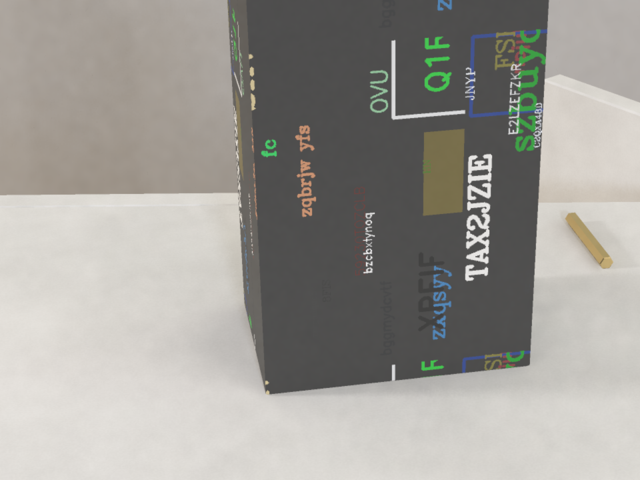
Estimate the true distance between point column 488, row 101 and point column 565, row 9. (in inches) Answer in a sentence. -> My estimate is 106 in.
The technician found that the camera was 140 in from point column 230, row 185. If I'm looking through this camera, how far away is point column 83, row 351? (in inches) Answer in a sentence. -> It's 21 in away.
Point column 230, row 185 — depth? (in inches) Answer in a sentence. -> The stated value is 140 in.
